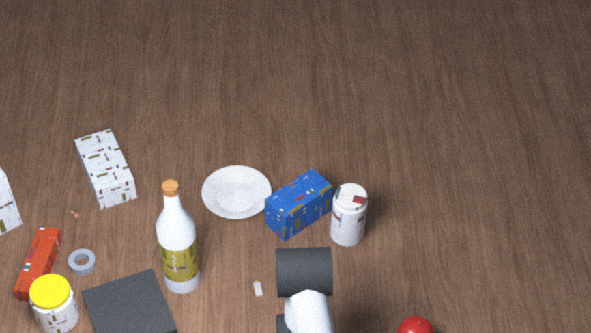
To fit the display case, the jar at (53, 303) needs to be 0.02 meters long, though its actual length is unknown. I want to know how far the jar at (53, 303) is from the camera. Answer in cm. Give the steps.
Real span ~ 12.4 cm
Opposite edges: (44, 275), (63, 332)
Apparent span = sqrt((63 - 44)**2 + (332 - 275)**2) = 60 px
Focal length ~ 920 px
Depth = focal length * real span / apparent span = 920 * 12.4 / 60 = 190.1 cm
